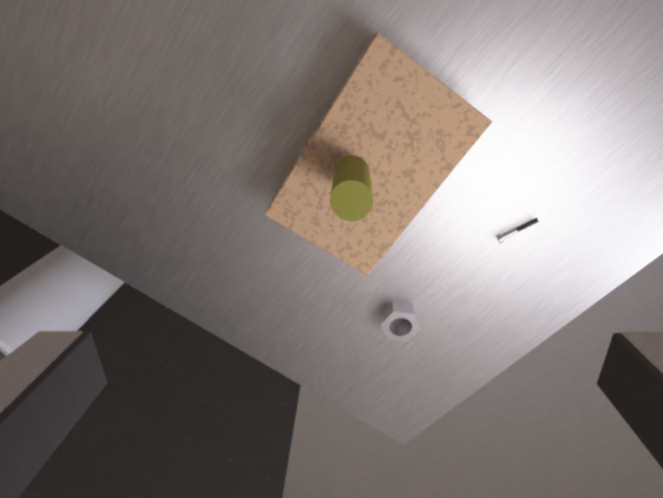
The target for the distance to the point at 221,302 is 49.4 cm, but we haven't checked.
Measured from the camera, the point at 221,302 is 37 cm away.
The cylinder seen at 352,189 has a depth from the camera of 21.2 cm.
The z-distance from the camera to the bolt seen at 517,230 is 31.4 cm.
